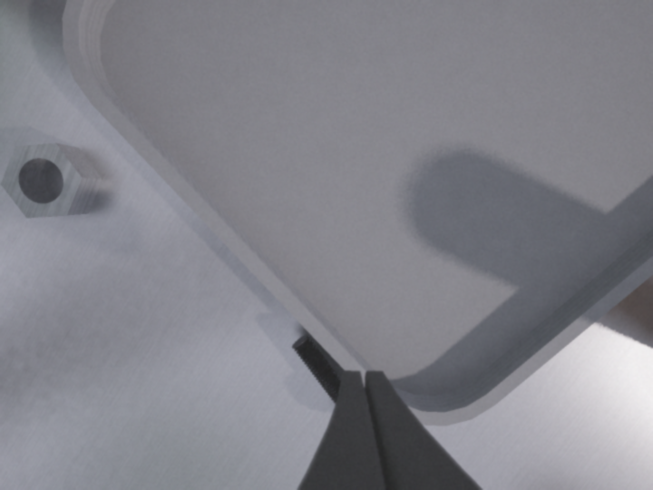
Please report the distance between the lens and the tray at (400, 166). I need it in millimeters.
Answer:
153 mm
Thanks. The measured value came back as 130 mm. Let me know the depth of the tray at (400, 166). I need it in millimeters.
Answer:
130 mm
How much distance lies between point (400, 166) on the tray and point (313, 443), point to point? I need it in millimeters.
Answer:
102 mm
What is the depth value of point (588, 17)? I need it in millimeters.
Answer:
124 mm
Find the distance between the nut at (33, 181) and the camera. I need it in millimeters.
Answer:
128 mm
